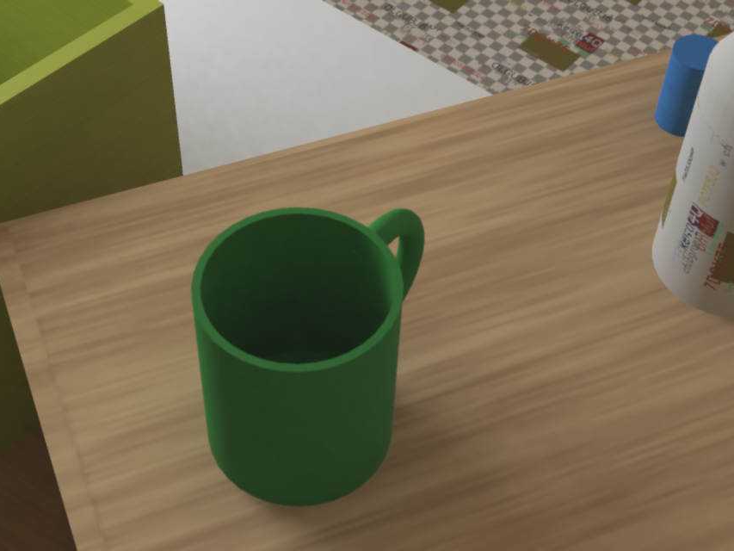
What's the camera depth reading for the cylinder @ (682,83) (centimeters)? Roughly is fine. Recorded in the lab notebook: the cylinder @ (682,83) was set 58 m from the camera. It looks closer to 58 centimetres, so I'd double-check that 58 m.
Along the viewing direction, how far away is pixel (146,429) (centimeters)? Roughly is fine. About 49 centimetres.
